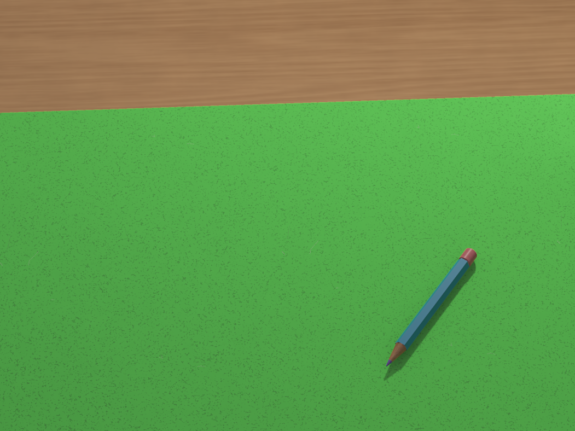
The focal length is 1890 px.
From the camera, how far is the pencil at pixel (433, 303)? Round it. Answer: about 1.4 m
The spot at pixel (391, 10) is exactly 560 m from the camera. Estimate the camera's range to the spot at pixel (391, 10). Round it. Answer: That 560 m doesn't fit this picture. I'd estimate 2.4 m.
